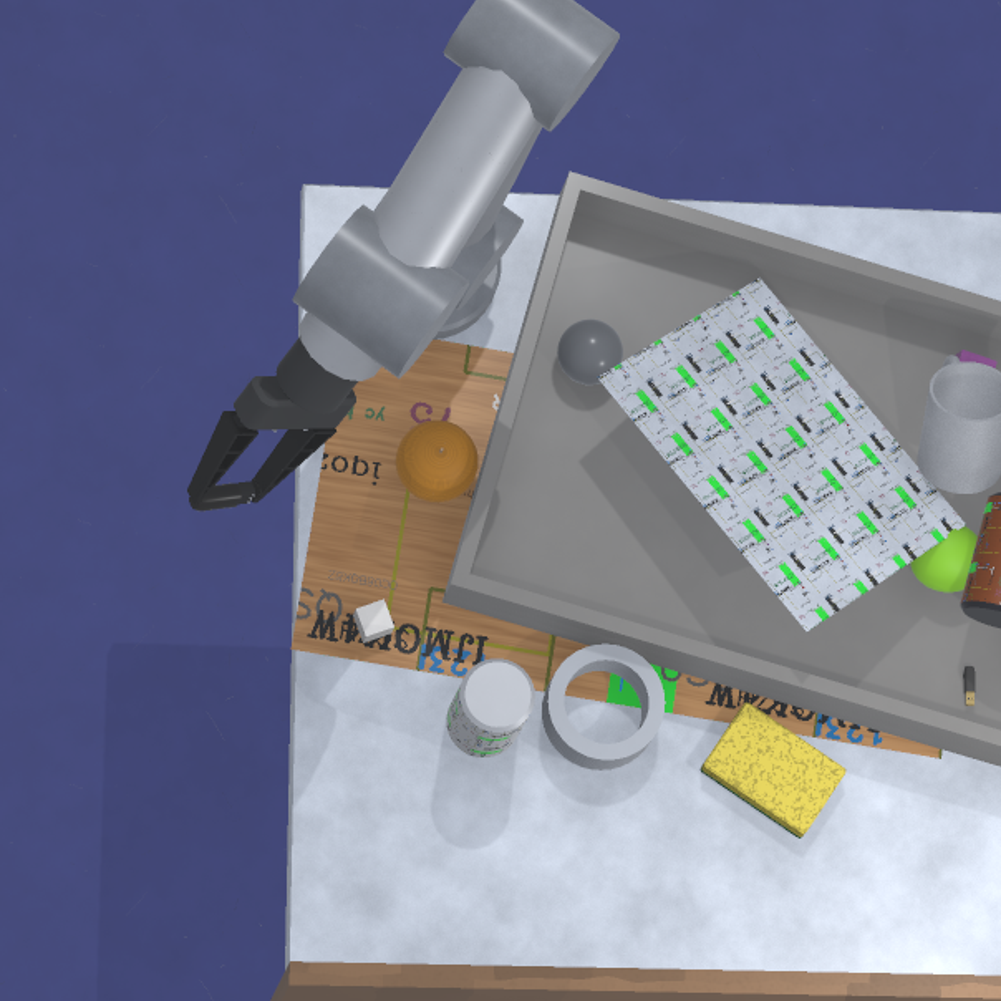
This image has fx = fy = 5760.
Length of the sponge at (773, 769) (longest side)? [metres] approximately 0.11 metres
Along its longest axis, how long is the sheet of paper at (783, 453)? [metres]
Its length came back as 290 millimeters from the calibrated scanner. 0.29 metres
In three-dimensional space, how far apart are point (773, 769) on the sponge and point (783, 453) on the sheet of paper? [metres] approximately 0.28 metres
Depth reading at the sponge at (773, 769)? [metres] approximately 5.05 metres
